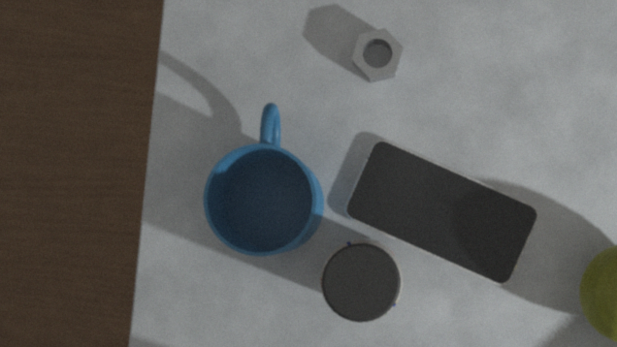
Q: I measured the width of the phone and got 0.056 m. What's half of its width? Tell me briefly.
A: It works out to 0.028 m.
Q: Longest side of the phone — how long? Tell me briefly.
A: 0.116 m.
